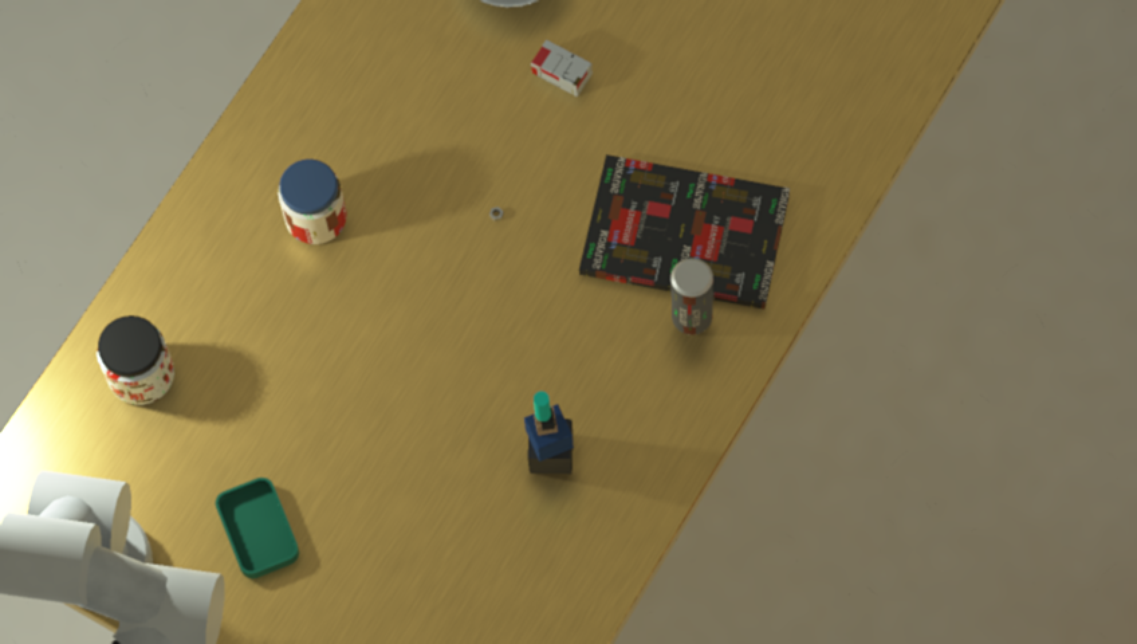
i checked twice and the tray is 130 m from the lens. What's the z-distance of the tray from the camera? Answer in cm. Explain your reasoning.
130 m can't be right, so I'll go by the picture.
Real span ≈ 7.5 cm
Edges: (229, 538), (284, 517)
Apparent span = √((284 - 229)² + (538 - 517)²) = 59 px
Focal length ≈ 3410 px
Distance from the camera = focal length × real span / apparent span = 3410 × 7.5 / 59 = 433.5 cm
